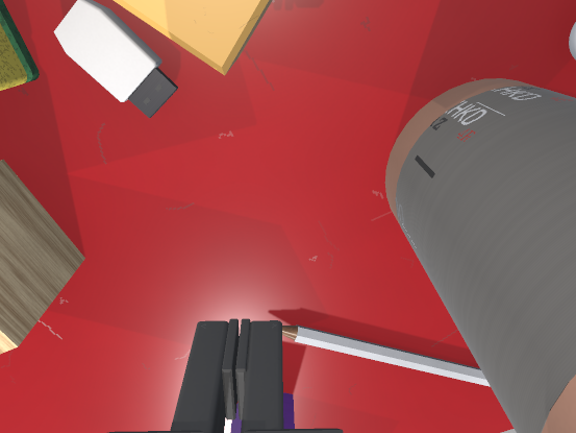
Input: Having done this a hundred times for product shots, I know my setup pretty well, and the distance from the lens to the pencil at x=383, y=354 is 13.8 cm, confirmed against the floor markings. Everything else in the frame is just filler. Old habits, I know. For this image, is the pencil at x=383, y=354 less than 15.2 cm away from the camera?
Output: Yep
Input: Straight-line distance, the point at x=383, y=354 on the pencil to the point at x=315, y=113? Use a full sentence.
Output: In the real scene, the point at x=383, y=354 on the pencil and the point at x=315, y=113 are separated by 8.7 cm, point to point.
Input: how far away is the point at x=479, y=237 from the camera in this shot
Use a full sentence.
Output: The camera sees the point at x=479, y=237 at a depth of 6.3 cm.
